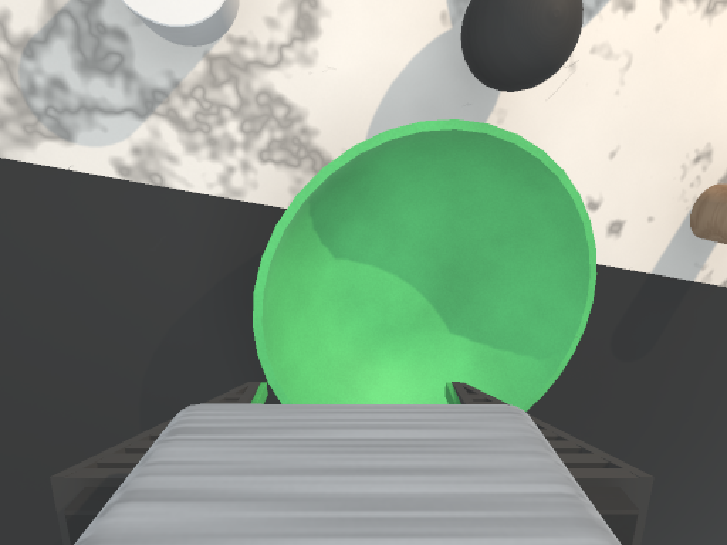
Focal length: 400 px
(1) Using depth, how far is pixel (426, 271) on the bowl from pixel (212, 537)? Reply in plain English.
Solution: Pixel (426, 271) on the bowl and pixel (212, 537) are 151 millimeters apart.
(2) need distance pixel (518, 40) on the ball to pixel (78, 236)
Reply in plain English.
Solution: The vector from pixel (518, 40) on the ball to pixel (78, 236) has a length of 167 millimeters.
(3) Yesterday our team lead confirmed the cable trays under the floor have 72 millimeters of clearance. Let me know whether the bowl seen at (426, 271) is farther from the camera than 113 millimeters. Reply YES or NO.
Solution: YES
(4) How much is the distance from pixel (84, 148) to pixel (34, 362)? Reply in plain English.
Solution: From pixel (84, 148) to pixel (34, 362) it is 87 millimeters.
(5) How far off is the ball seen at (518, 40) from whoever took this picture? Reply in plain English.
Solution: The distance between the lens and the ball seen at (518, 40) is 127 millimeters.
